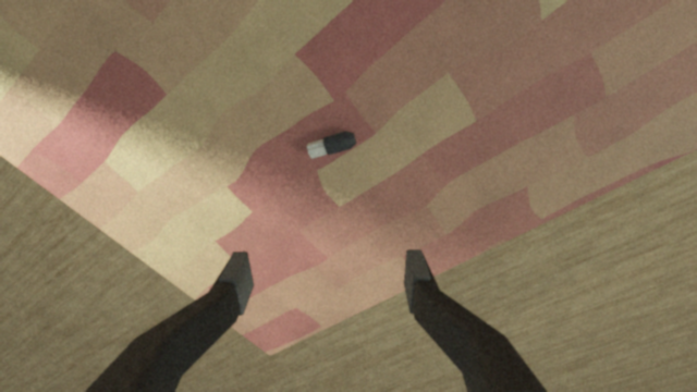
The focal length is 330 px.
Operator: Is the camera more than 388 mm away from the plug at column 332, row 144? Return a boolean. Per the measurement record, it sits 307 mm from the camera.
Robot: false
